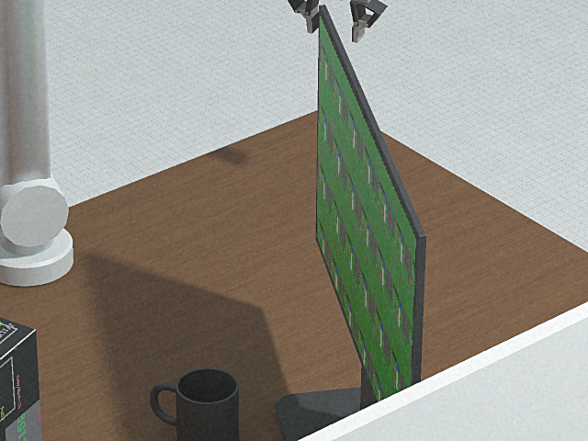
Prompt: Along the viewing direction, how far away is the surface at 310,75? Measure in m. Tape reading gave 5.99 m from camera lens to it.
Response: 5.99 m

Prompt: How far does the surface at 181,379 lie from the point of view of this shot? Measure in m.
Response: Approx. 3.18 m

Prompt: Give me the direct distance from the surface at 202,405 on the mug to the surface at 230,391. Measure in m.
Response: Approx. 0.07 m

